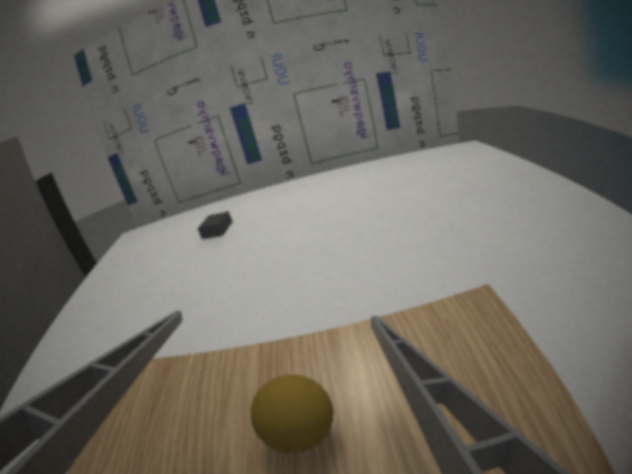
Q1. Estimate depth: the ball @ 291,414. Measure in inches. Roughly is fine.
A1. approximately 4 inches

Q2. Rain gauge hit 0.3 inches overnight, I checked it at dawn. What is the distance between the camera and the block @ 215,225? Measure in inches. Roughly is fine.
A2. approximately 14 inches

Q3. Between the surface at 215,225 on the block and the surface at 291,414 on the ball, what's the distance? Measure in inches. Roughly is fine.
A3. approximately 12 inches

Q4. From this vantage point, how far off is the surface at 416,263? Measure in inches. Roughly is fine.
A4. approximately 9 inches

